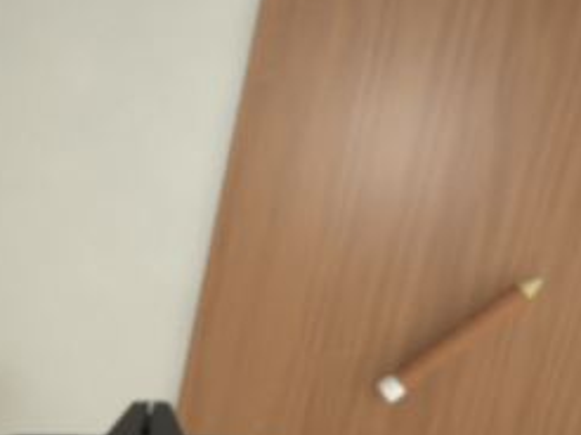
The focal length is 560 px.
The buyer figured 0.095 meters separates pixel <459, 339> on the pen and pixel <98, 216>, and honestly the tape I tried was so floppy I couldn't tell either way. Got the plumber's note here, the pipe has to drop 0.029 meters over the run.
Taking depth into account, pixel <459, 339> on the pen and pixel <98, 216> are 0.188 meters apart.
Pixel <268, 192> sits 0.273 meters from the camera.
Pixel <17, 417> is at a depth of 0.262 meters.
